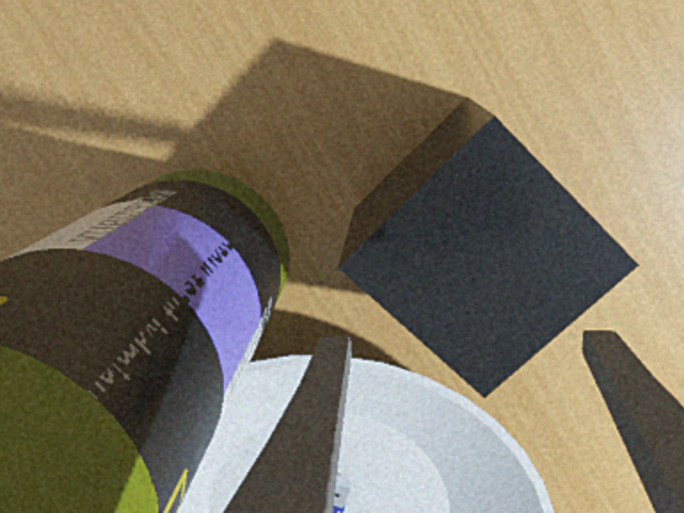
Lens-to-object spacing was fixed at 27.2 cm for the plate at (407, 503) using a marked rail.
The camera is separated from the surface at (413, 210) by 16.2 cm.
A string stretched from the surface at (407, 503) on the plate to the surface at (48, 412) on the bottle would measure 20.9 cm.
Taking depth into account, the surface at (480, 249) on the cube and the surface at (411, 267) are 2.1 cm apart.
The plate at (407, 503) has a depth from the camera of 27.2 cm.
